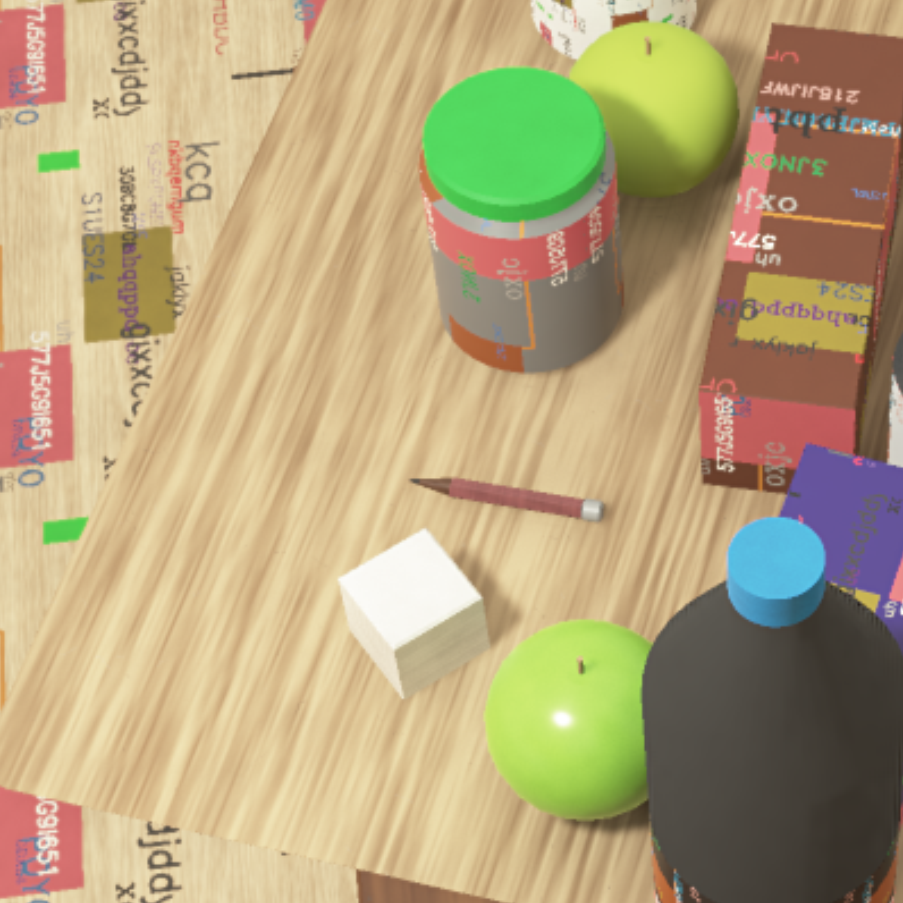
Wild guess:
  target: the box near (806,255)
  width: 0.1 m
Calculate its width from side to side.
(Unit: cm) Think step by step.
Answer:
Depth ≈ 126.8 cm
Endpoints: (728, 248), (885, 273)
Span in the image = √((885 − 728)² + (273 − 248)²) = 159 px
Focal length ≈ 2940 px
Real span = depth × span in the image / focal length = 126.8 × 159 / 2940 = 6.9 cm
